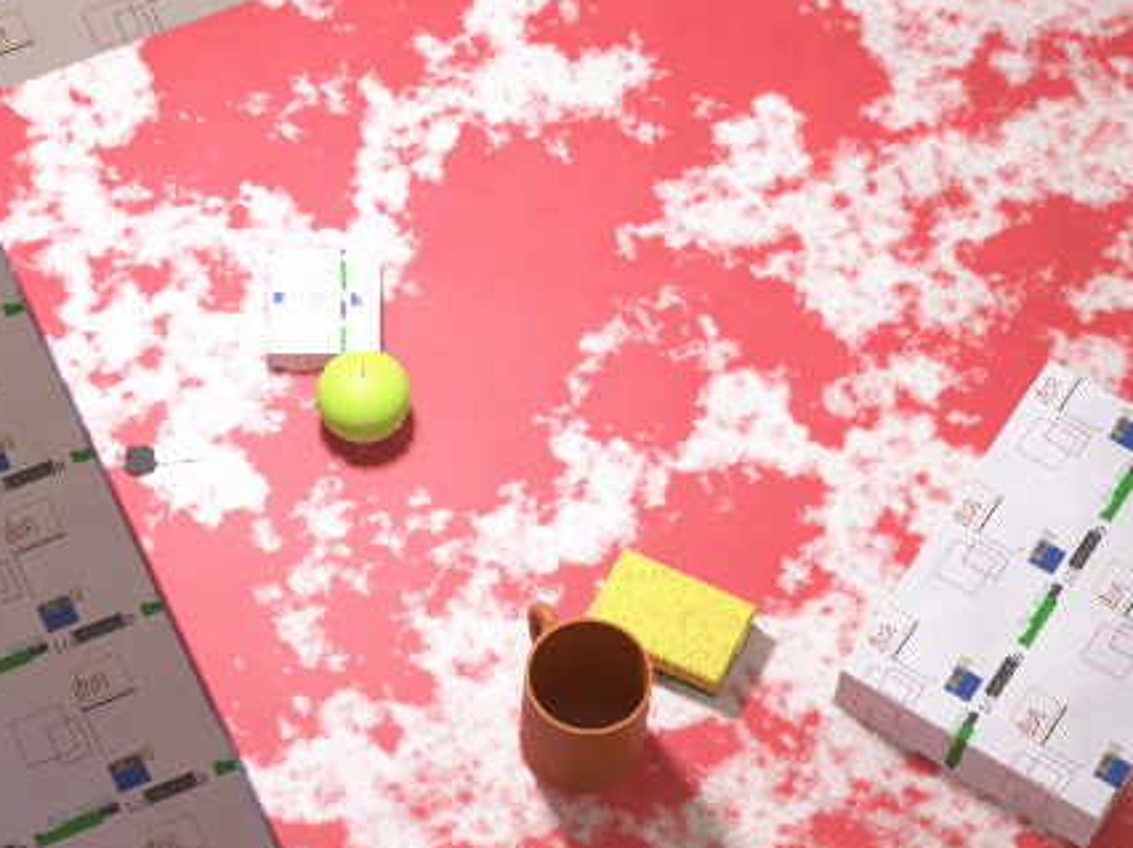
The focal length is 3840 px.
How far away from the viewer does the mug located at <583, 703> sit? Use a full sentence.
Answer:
Along the camera's viewing axis, the mug located at <583, 703> is 264 centimetres out.
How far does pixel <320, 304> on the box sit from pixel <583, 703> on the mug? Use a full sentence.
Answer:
Measured point to point, pixel <583, 703> on the mug and pixel <320, 304> on the box are 36 centimetres apart.
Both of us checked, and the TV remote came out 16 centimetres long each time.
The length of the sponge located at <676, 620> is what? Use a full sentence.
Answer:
The longest visible dimension of the sponge located at <676, 620> is 10 centimetres.
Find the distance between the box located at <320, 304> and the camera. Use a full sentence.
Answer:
In camera coordinates, the box located at <320, 304> has a depth of 276 centimetres.
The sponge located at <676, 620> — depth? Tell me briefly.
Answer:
The sponge located at <676, 620> sits 265 centimetres from the camera.
